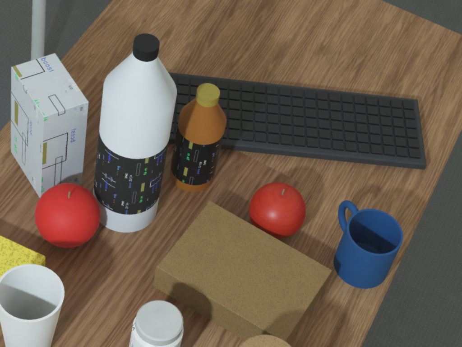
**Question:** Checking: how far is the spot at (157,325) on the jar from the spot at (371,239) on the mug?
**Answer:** About 0.37m.

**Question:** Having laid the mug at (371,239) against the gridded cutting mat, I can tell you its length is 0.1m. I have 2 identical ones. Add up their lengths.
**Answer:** 0.2m.

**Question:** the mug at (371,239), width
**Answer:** About 0.07m.

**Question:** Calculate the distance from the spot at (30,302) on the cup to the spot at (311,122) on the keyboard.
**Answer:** About 0.49m.

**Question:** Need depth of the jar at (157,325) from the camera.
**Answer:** About 1.24m.

